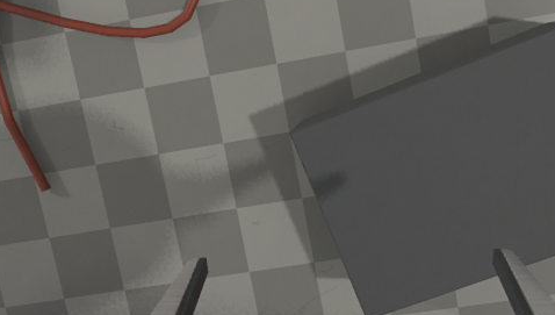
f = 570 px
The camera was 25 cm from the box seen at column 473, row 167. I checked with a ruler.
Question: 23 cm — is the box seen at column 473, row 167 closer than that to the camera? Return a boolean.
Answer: False

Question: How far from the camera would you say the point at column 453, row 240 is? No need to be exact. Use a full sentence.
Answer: Relative to the camera, the point at column 453, row 240 sits at a depth of 26 cm.

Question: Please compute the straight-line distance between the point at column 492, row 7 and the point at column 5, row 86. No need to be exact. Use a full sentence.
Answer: The straight-line distance between the point at column 492, row 7 and the point at column 5, row 86 is 27 cm.

